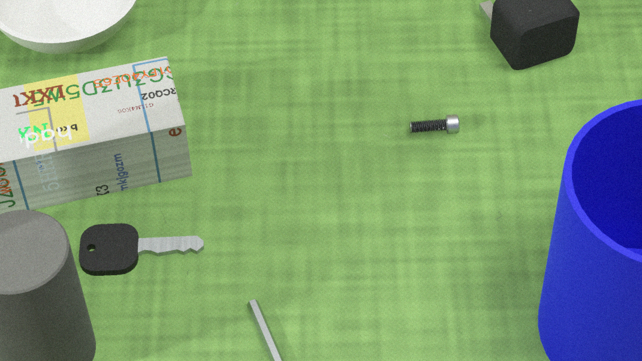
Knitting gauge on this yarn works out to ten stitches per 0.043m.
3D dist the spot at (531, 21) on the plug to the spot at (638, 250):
0.128m
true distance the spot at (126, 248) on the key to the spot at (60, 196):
0.044m
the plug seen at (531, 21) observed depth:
0.673m
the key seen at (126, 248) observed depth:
0.627m
